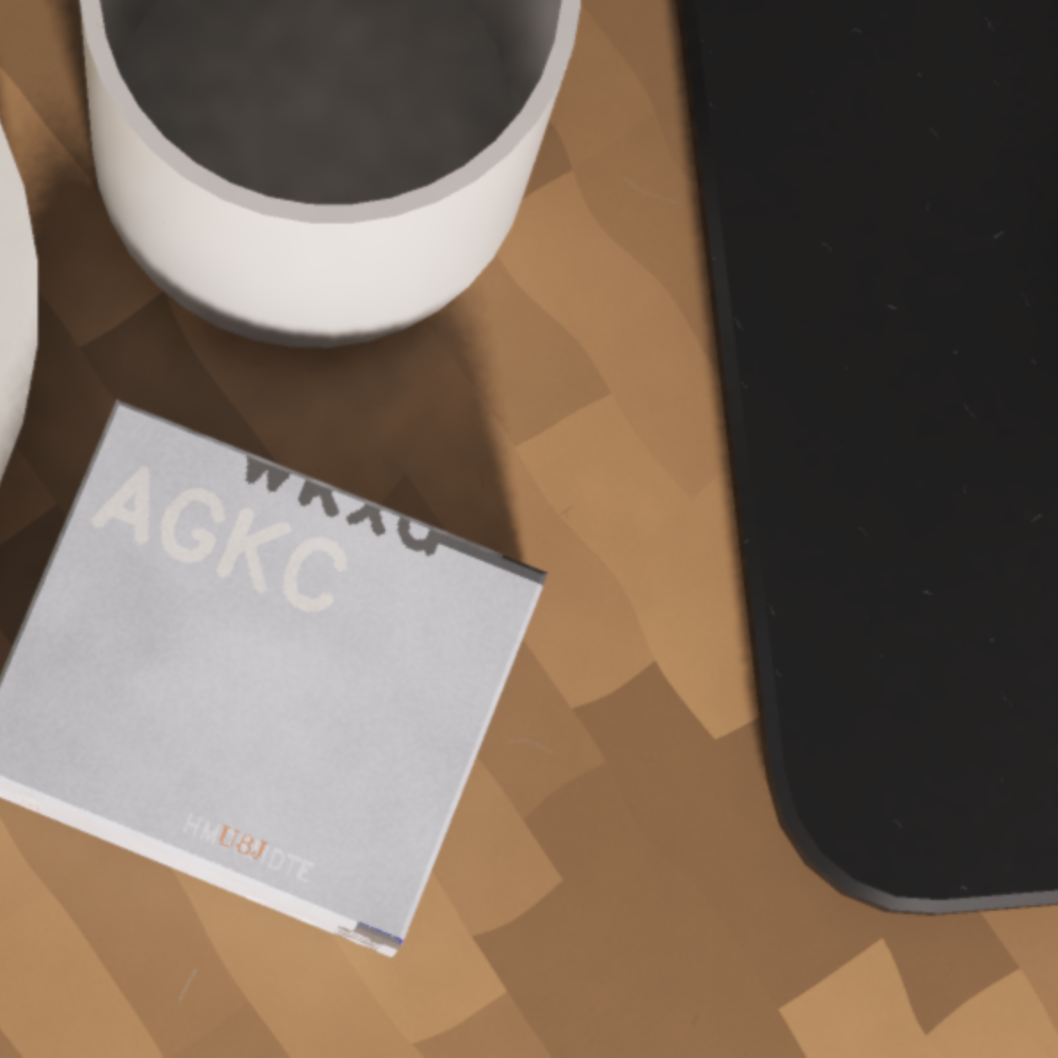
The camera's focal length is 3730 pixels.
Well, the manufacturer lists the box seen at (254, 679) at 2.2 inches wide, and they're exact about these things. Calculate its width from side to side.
2.2 inches
